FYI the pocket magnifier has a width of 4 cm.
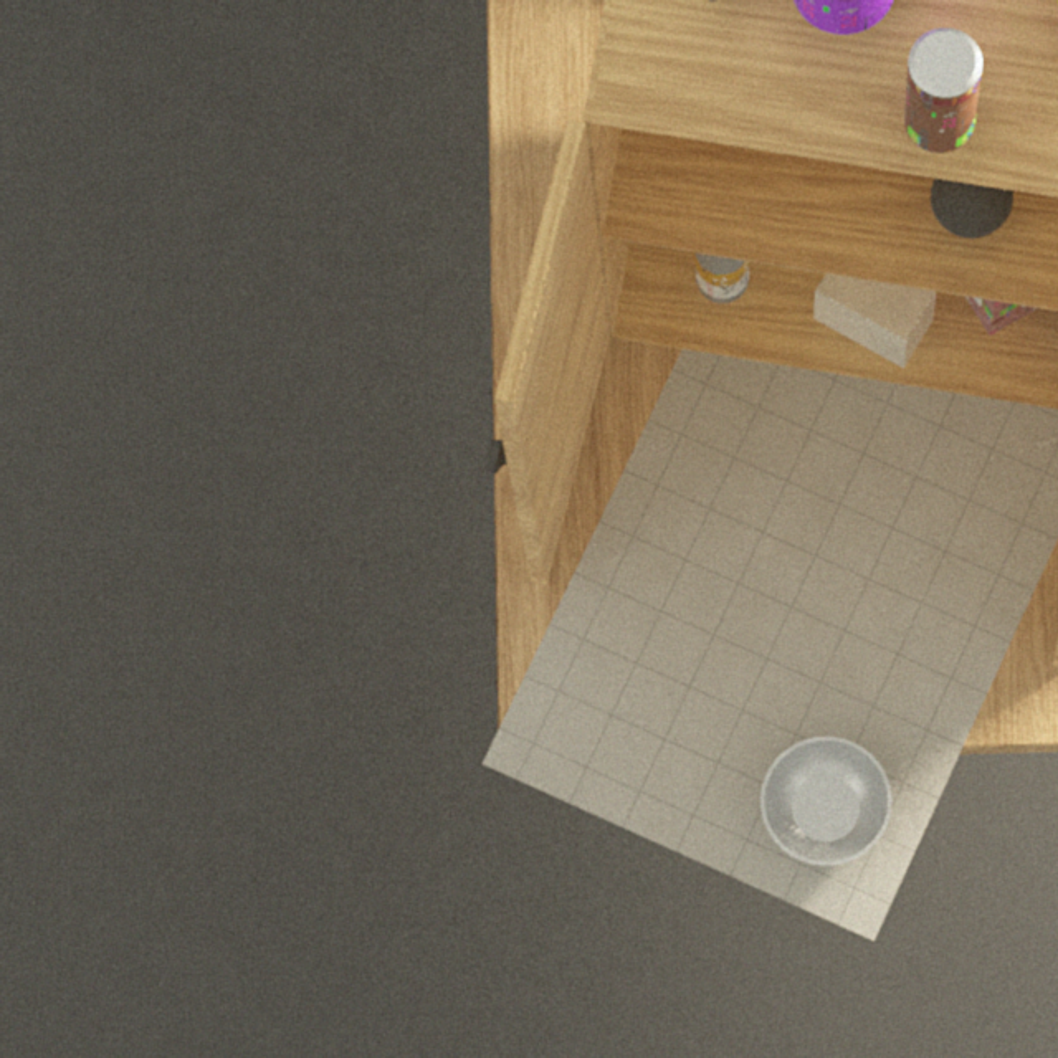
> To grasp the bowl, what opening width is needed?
Around 11 cm across.
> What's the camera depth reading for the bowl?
Roughly 413 cm from the viewpoint.
